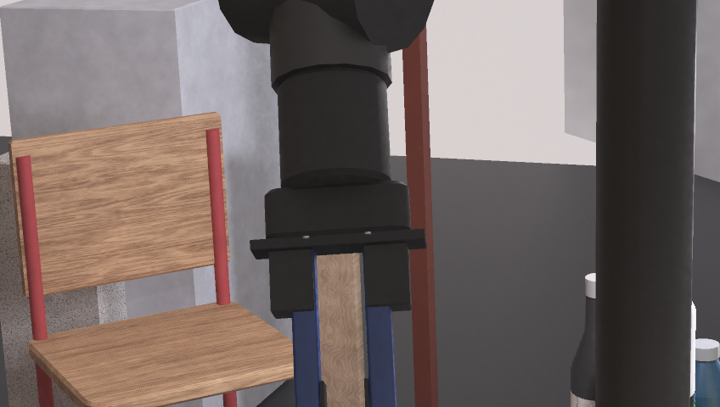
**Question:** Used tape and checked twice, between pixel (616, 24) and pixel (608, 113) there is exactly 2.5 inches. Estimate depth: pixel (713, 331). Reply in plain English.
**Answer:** The depth is 179.1 inches.

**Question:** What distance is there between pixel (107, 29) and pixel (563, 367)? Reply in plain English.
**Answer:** I get 58.2 inches.

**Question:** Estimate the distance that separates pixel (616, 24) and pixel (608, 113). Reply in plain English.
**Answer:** 2.5 inches

